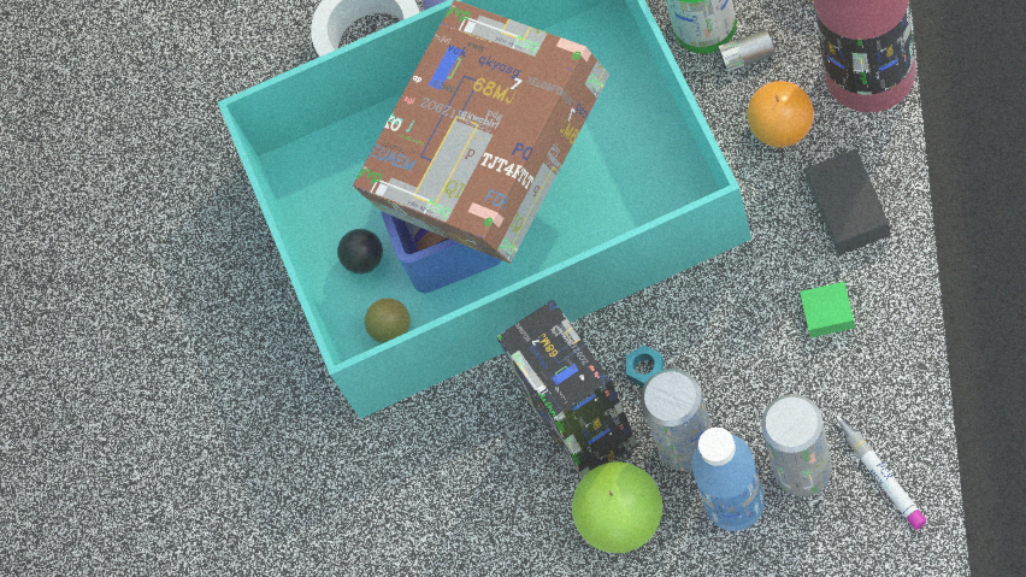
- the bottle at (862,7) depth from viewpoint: 2.4 meters
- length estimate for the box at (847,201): 0.09 meters
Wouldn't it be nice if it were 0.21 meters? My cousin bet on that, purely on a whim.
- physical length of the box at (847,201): 0.09 meters
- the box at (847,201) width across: 0.05 meters
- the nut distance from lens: 2.5 meters
